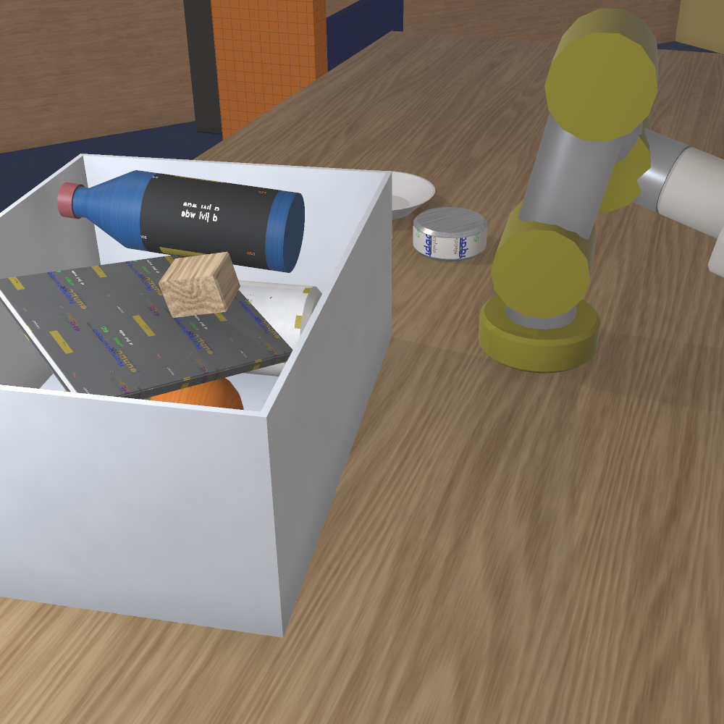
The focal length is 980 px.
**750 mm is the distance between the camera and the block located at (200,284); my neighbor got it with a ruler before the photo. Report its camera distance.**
From what you told me, 750 mm.

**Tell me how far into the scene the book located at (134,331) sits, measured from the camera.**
742 mm.

